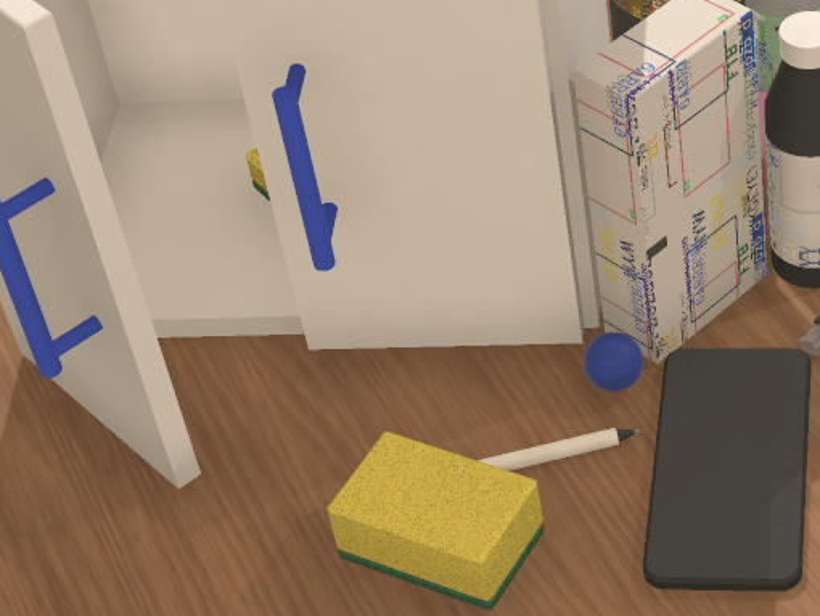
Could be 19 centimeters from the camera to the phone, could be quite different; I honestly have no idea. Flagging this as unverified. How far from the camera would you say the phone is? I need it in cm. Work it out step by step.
Actual size ≈ 7.5 cm
Edges: (654, 466), (806, 472)
Size in the image = √((806 − 654)² + (472 − 466)²) = 152 px
Focal length ≈ 2240 px
Distance = focal length × actual size ÷ size in the image = 2240 × 7.5 ÷ 152 = 110.5 cm
